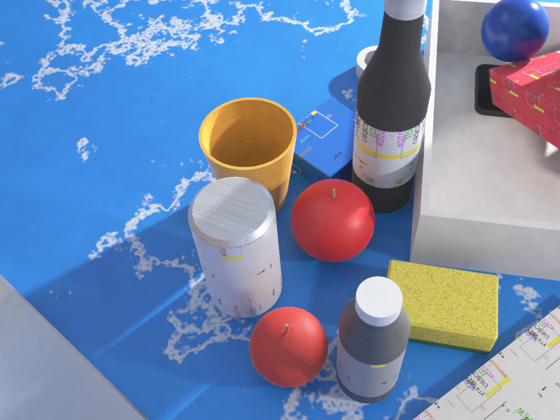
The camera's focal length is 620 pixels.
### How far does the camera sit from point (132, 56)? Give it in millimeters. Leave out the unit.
762

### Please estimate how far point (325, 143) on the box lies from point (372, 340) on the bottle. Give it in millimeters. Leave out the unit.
259

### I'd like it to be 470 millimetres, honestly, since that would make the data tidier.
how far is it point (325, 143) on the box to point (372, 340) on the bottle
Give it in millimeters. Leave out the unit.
259

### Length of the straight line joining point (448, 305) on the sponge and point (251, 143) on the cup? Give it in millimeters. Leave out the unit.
244

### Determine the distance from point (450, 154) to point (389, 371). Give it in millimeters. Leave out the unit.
277

